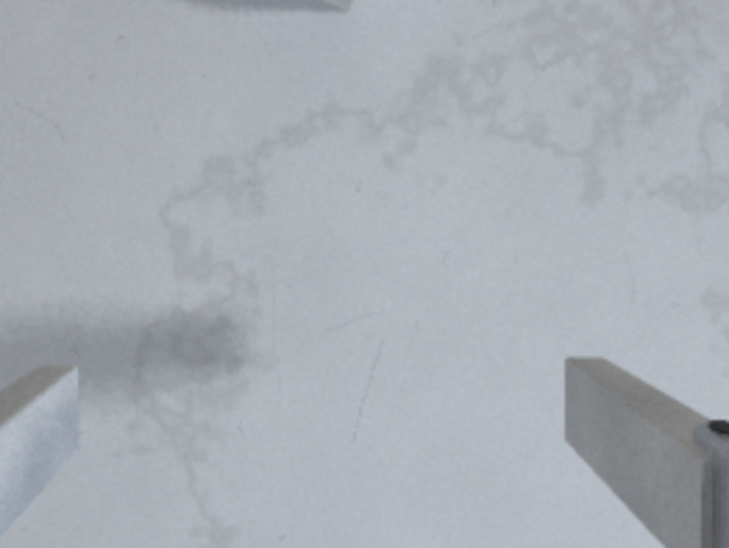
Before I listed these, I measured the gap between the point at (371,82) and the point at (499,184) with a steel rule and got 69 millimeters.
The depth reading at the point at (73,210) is 286 millimeters.
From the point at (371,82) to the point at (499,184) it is 69 millimeters.
